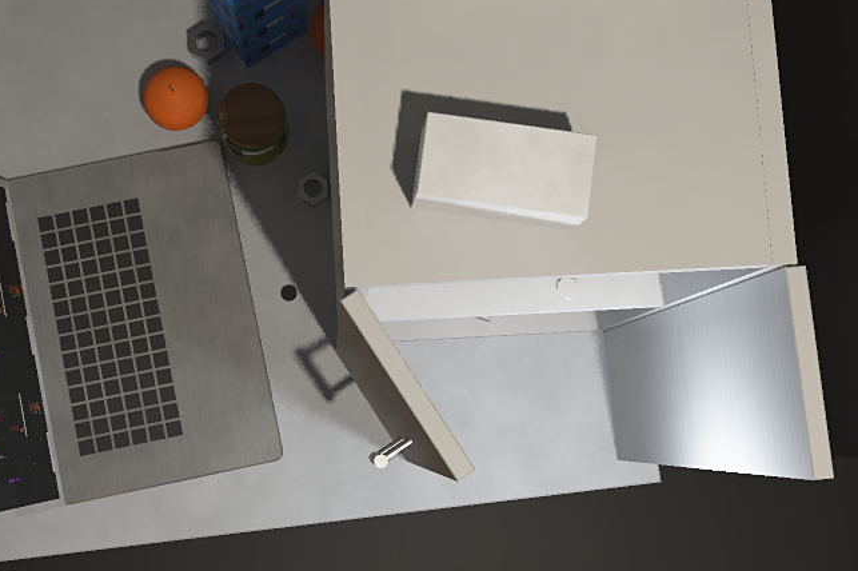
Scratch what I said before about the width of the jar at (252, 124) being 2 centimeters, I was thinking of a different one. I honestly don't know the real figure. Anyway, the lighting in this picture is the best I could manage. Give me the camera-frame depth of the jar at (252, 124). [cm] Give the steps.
True size ≈ 7.1 cm
Opposite edges: (218, 124), (286, 124)
Size in the image = 286 - 218 = 68 px
Focal length ≈ 1320 px
Depth = focal length * true size / size in the image = 1320 * 7.1 / 68 = 137.8 cm
